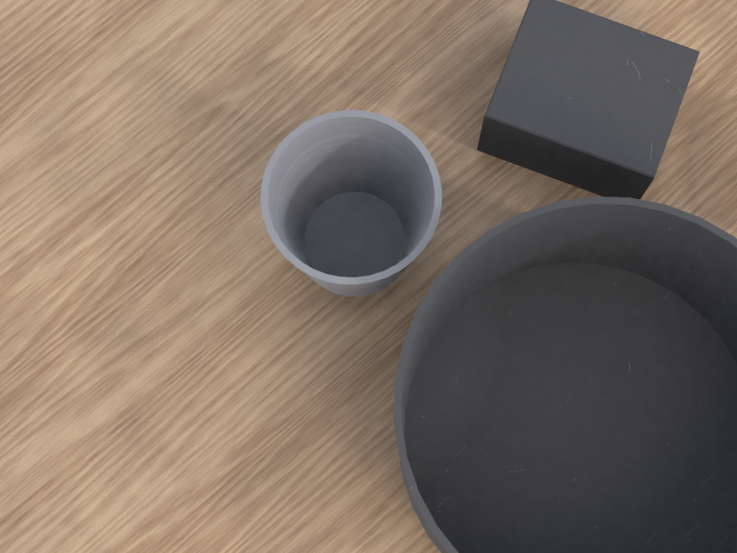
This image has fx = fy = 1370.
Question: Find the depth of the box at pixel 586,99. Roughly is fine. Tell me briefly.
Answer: Relative to the camera, the box at pixel 586,99 sits at a depth of 24 inches.

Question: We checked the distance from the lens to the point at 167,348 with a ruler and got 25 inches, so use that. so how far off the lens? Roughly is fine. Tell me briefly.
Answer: The point at 167,348 sits 25 inches from the camera.

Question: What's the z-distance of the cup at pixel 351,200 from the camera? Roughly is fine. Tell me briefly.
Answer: Along the camera's viewing axis, the cup at pixel 351,200 is 25 inches out.

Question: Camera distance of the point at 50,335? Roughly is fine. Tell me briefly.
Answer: The point at 50,335 has a depth from the camera of 25 inches.

